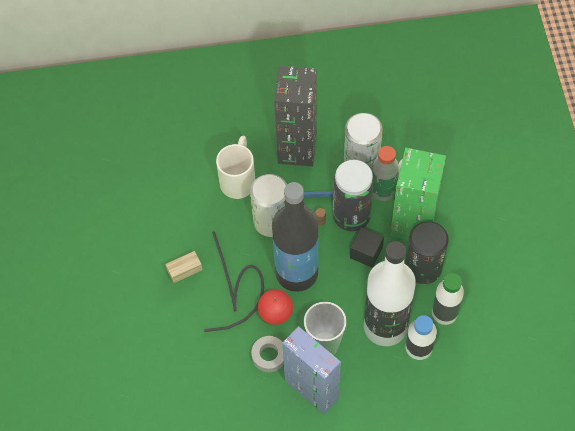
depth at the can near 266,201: 2.01 meters.
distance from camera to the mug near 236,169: 2.17 meters.
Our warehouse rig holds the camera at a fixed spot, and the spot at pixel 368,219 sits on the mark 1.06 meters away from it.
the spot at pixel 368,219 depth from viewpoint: 1.06 meters.
